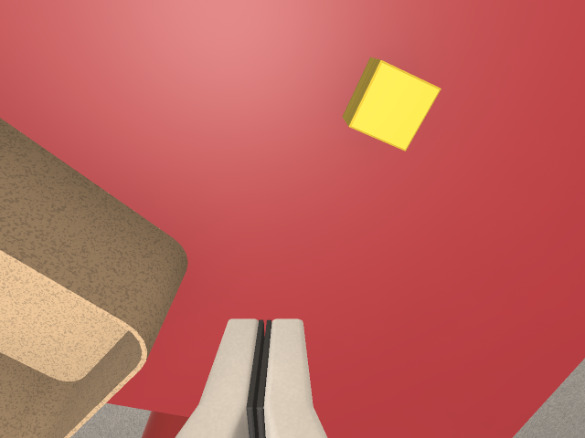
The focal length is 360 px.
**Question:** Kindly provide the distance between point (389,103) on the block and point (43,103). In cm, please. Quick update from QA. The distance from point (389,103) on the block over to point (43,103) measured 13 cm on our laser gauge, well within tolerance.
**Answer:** According to the information above, 13 cm.

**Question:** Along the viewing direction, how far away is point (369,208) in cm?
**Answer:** The depth is 16 cm.

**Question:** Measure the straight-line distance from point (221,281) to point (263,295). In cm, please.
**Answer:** I get 2 cm.

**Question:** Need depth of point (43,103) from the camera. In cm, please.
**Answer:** That's 14 cm.

